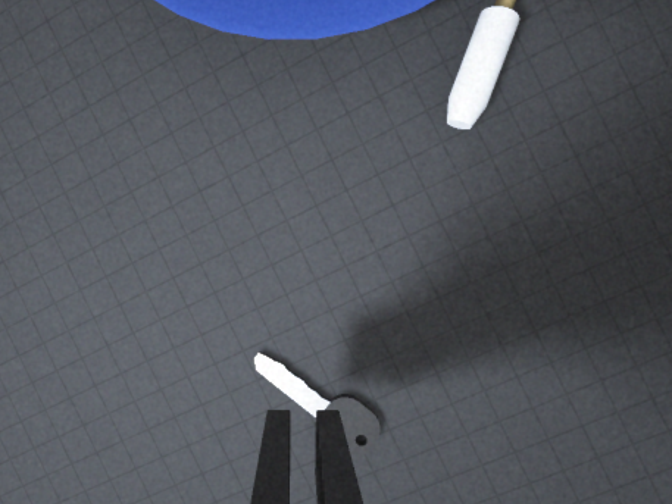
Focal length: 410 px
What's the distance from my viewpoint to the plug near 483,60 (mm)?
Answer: ~127 millimetres
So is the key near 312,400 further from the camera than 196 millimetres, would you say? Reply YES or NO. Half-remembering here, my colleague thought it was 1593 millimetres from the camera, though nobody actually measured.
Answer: NO
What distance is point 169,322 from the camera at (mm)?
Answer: ~143 millimetres
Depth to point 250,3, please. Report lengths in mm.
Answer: ~122 millimetres
